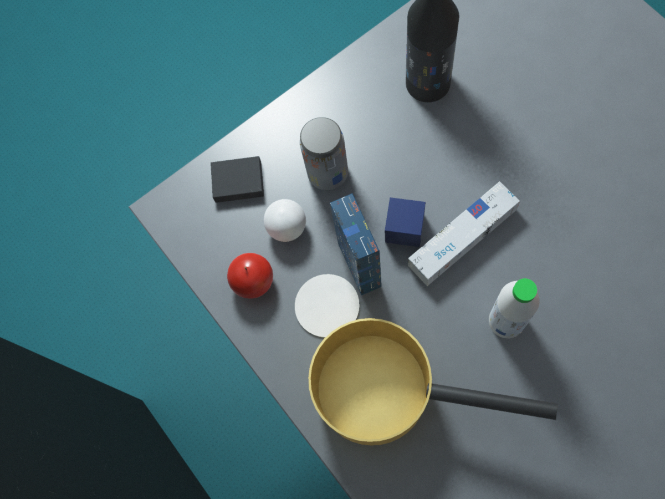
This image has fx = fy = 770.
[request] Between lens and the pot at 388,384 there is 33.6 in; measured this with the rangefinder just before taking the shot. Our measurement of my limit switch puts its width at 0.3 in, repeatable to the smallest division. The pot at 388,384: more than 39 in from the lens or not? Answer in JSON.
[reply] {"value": false}
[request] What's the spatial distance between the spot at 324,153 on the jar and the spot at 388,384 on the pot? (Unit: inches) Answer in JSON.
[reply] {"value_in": 10.4}
